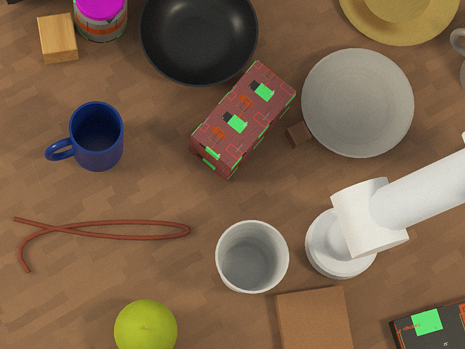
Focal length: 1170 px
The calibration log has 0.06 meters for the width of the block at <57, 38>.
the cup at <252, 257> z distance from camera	2.08 meters
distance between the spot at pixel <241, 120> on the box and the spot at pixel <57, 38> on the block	0.36 meters
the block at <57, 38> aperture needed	0.06 meters
